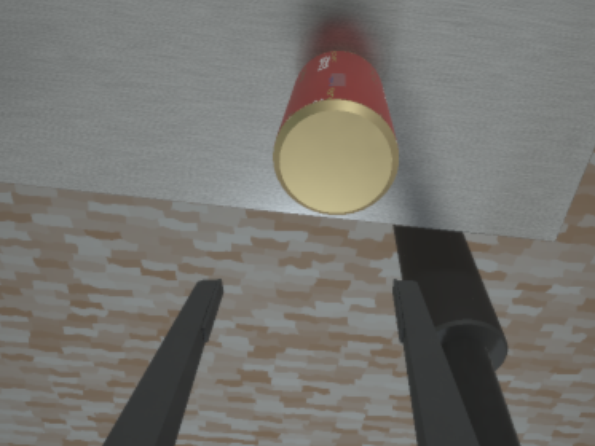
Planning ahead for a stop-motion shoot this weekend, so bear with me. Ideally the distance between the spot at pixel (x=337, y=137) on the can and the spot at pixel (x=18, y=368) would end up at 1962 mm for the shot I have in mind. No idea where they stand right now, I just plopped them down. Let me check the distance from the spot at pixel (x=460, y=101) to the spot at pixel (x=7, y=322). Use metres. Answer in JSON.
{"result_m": 1.644}
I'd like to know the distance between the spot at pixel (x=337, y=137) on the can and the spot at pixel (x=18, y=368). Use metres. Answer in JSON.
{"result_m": 1.807}
